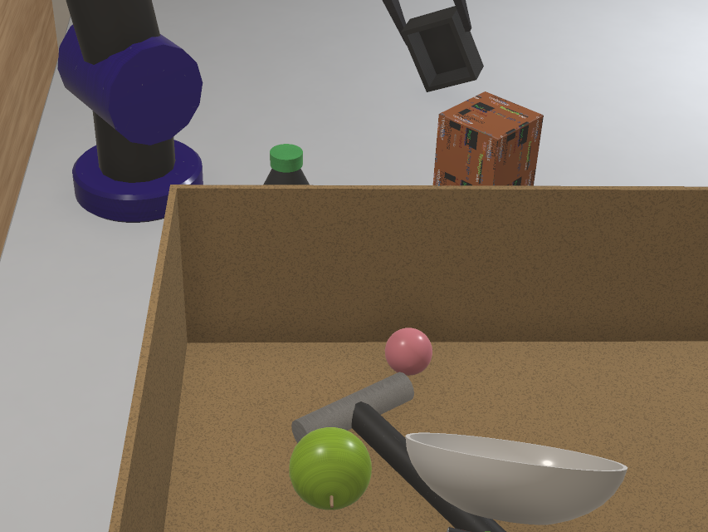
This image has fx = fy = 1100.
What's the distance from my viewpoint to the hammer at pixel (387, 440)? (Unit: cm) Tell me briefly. The camera is 89.7 centimetres from the hammer at pixel (387, 440).
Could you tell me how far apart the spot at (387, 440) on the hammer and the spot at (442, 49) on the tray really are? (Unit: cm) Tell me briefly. They're about 71.9 centimetres apart.
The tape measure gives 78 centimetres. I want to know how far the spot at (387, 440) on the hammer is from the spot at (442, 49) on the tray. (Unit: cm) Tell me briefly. Using the given value, 78 centimetres.
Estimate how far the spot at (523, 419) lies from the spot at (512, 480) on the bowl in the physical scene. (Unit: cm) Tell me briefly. 24.3 centimetres
